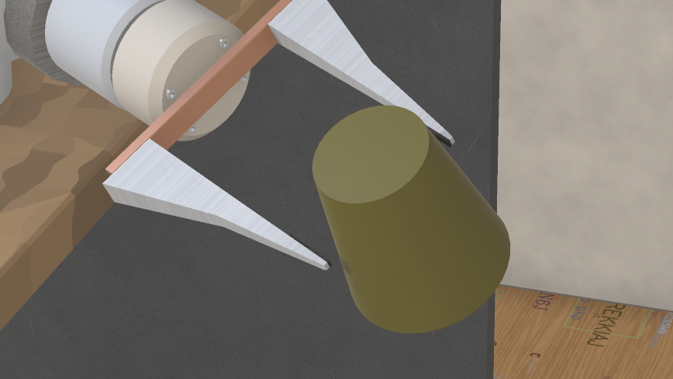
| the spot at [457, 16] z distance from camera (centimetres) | 217 |
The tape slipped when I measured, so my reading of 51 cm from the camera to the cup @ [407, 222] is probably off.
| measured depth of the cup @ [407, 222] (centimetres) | 124 |
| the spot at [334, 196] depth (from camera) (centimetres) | 124 |
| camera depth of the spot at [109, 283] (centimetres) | 237 |
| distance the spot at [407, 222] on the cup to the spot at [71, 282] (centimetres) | 117 |
